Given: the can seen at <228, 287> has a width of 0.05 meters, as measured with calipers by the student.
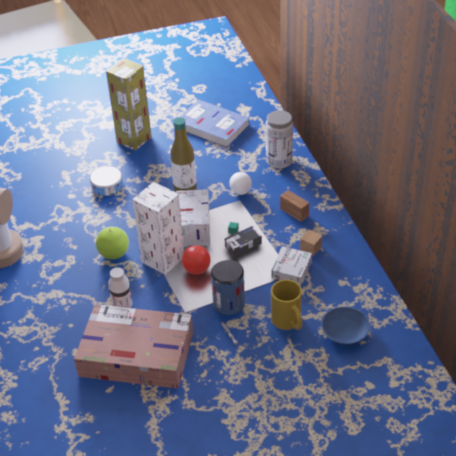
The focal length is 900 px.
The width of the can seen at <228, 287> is 0.05 meters.
